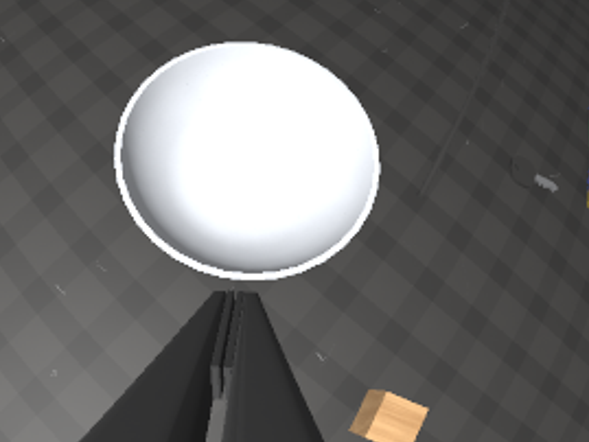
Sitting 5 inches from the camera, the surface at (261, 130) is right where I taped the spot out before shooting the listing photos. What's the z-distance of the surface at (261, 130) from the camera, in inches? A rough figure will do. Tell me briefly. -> Using the given value, 5 inches.
